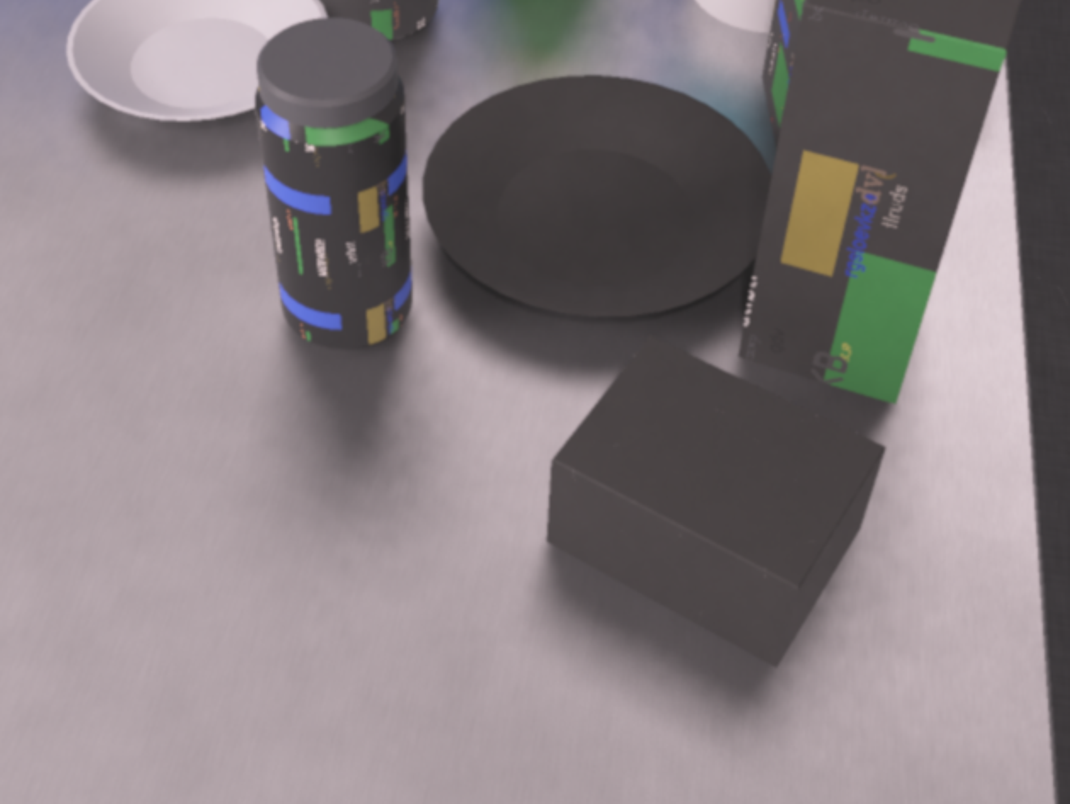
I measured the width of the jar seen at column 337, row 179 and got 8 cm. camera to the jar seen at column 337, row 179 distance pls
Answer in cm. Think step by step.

Real size = 8.0 cm, as given
Edges: (267, 189), (407, 175)
Size in pixels = √((407 − 267)² + (189 − 175)²) = 141 px
Focal length ≈ 1570 px
Depth = focal length × real size ÷ size in pixels = 1570 × 8.0 ÷ 141 = 89.1 cm
